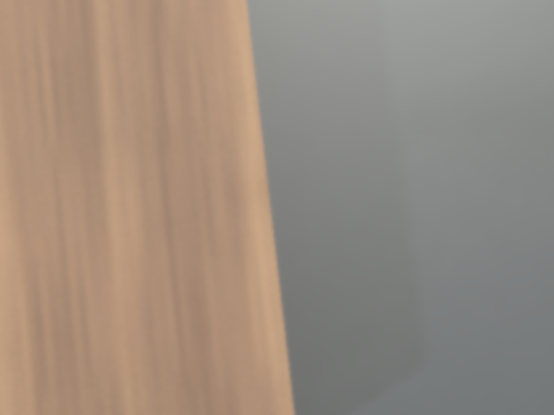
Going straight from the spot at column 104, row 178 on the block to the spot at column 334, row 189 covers 6.6 centimeters.
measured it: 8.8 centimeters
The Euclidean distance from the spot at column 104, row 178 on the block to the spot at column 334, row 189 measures 8.8 centimeters.
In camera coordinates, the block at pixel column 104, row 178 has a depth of 26.3 centimeters.
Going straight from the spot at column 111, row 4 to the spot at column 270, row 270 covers 7.5 centimeters.
